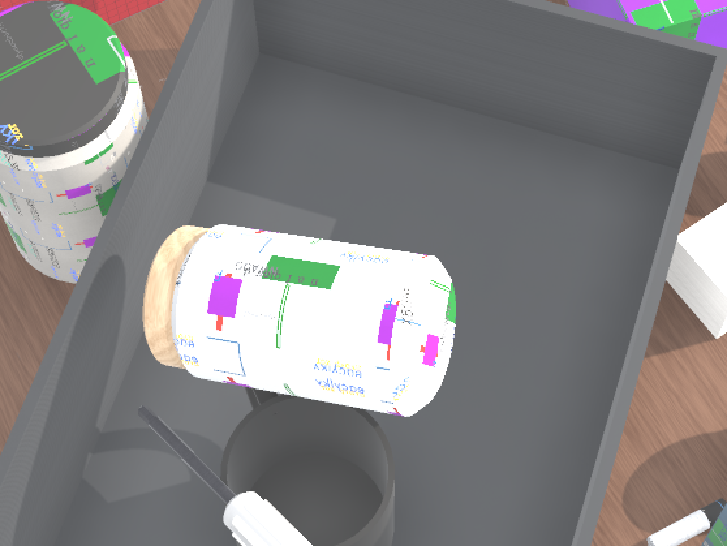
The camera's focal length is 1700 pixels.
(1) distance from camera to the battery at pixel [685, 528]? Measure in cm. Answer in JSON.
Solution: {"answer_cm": 84.9}
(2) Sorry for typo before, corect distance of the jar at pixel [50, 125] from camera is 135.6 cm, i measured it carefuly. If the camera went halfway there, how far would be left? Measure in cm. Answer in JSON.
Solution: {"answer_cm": 67.8}
